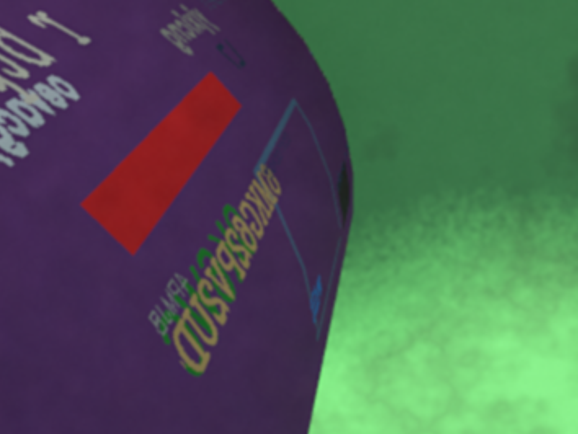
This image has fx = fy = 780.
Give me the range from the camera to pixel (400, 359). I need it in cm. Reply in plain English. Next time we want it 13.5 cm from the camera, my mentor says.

Depth: 11.5 cm.

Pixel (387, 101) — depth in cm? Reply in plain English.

It's 9.9 cm away.

